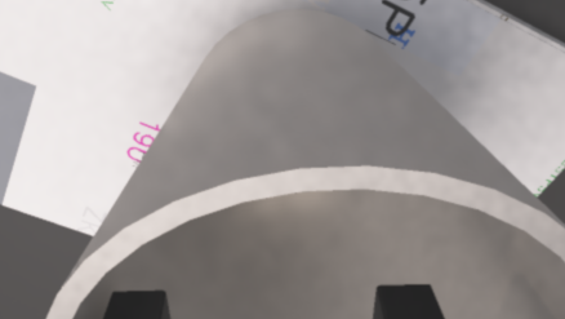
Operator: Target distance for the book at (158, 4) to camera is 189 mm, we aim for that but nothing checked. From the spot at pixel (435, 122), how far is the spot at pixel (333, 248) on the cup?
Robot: 77 mm.
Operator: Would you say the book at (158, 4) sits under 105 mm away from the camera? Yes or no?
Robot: No.
